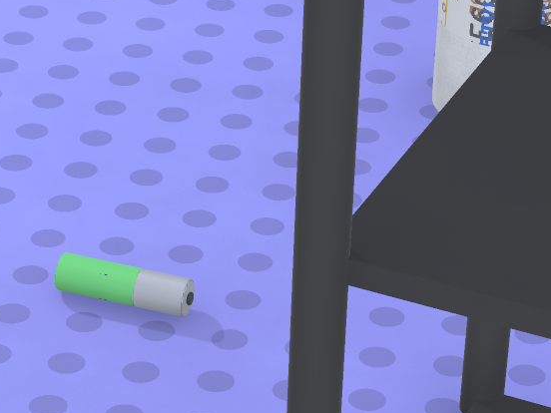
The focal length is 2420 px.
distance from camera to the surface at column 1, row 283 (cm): 90
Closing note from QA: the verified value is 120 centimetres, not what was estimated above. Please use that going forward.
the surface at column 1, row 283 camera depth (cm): 120
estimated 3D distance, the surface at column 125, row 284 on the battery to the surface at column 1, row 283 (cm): 7
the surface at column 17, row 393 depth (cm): 112
